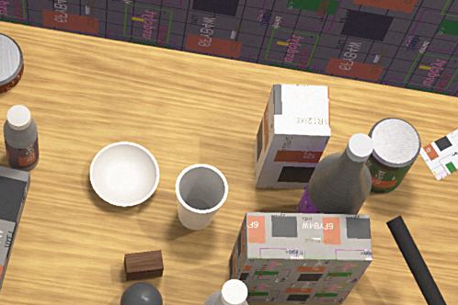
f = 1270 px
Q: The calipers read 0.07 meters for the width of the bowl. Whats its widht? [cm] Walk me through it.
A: True span = 7.0 cm, as given
There's nothing to calculate: the width is 7.0 cm.
